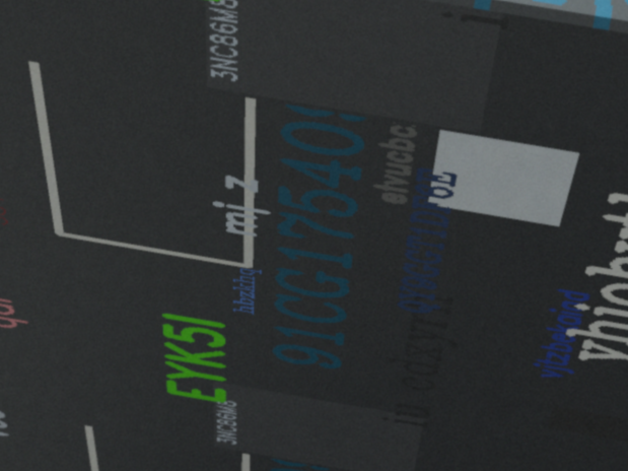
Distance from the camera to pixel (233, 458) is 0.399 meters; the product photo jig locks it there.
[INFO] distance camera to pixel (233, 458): 0.399 meters
